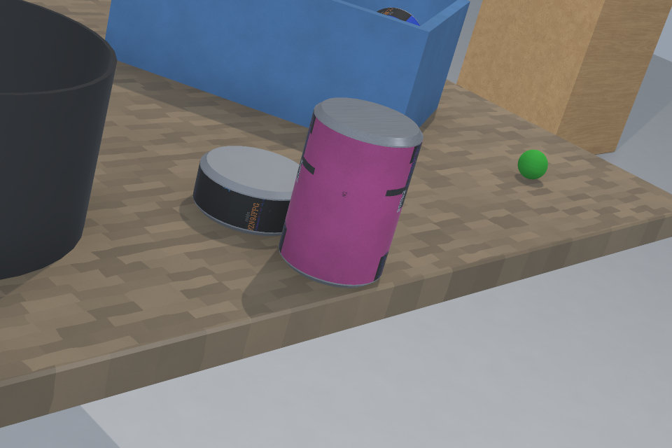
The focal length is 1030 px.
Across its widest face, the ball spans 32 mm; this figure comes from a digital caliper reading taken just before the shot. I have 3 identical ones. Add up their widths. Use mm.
96 mm
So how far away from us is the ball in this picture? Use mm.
1134 mm
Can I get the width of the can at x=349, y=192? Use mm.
84 mm
